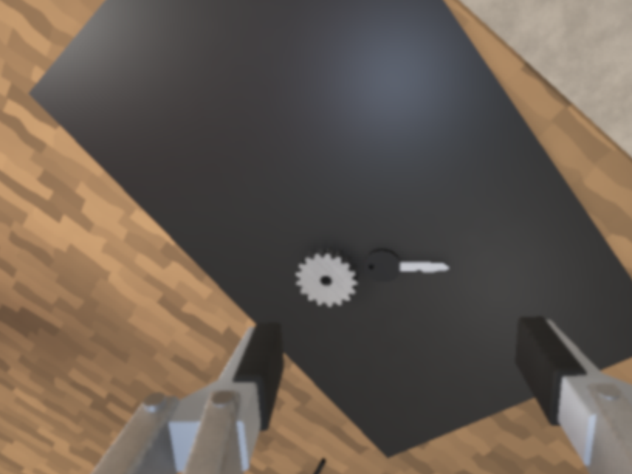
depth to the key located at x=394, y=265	26.3 centimeters
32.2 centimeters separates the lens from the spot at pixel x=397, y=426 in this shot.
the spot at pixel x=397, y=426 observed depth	32.2 centimeters
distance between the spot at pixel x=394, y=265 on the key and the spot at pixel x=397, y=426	13.4 centimeters
